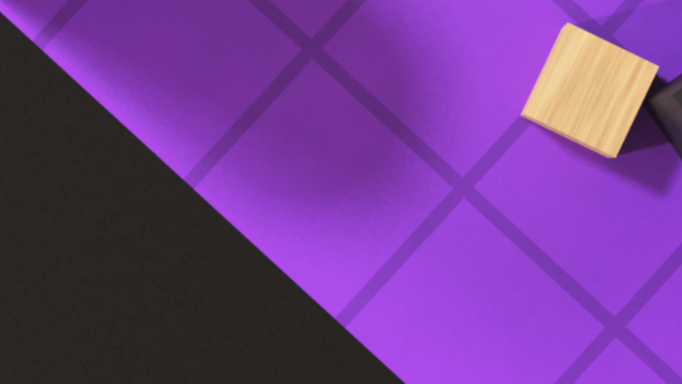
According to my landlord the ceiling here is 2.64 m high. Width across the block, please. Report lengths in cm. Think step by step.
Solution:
Depth ≈ 58.5 cm
Opposite edges: (543, 68), (636, 113)
Span in the image = √((636 − 543)² + (113 − 68)²) = 103 px
Focal length ≈ 2630 px
True span = depth × span in the image / focal length = 58.5 × 103 / 2630 = 2.3 cm
